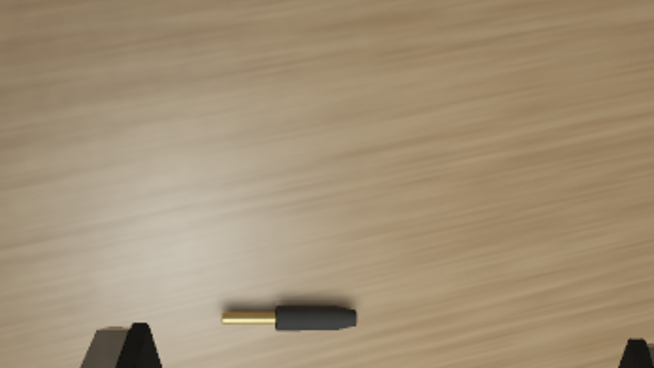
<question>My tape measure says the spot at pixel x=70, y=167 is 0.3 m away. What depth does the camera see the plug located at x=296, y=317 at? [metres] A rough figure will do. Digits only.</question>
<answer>0.32</answer>
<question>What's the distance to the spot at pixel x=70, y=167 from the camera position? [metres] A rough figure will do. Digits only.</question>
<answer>0.3</answer>
